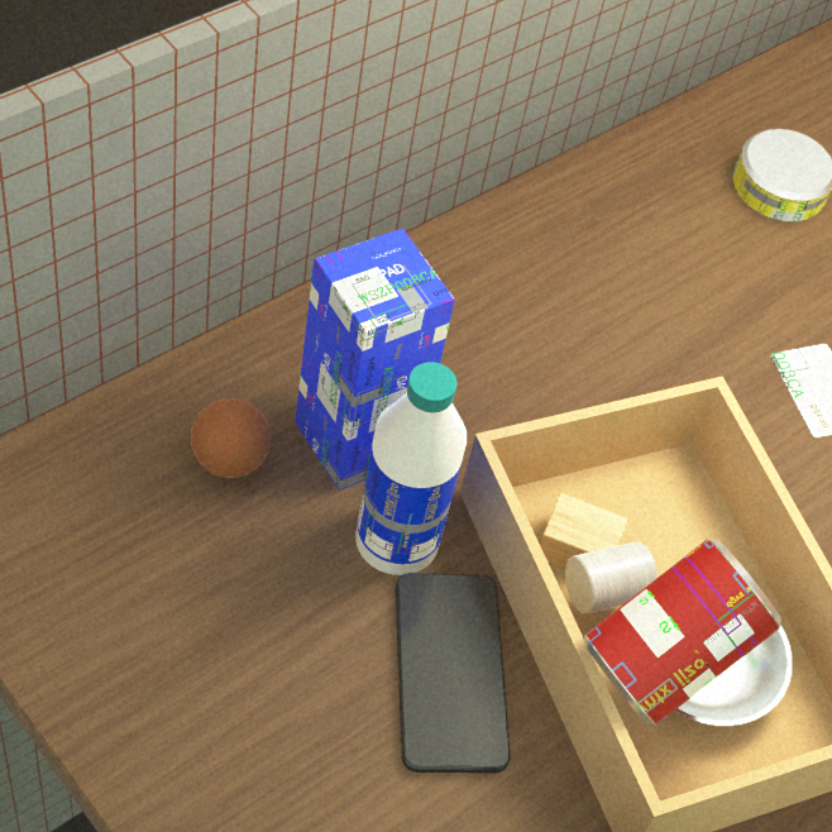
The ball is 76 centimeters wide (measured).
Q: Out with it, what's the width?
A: About 5 centimeters, going by the photo. Is 76 centimeters a typo?
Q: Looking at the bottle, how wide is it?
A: 6 centimeters.
